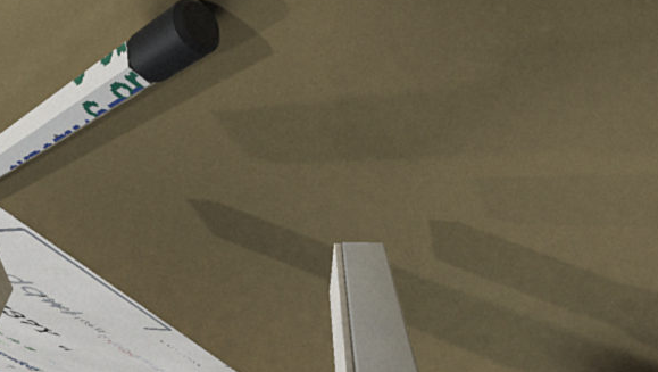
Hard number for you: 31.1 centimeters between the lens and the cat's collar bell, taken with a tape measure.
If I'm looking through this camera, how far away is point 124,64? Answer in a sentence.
The camera is 8.9 centimeters from point 124,64.

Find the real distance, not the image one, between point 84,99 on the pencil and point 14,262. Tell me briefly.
13.5 centimeters

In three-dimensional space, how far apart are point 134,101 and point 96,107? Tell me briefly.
1.1 centimeters or so.

